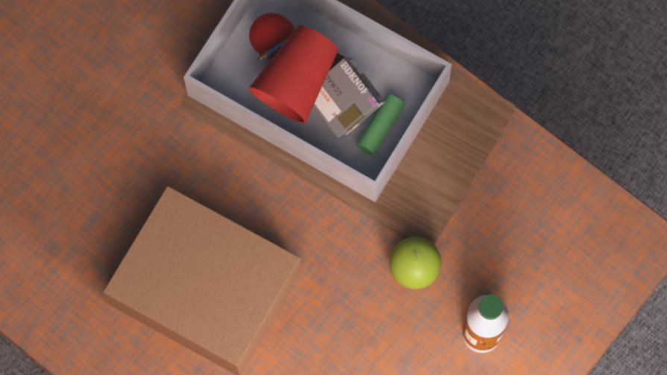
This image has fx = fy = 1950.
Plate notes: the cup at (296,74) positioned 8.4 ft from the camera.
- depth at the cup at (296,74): 8.4 ft
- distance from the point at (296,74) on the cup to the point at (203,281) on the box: 1 ft
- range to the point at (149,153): 8.8 ft
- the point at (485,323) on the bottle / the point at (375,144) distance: 1.1 ft
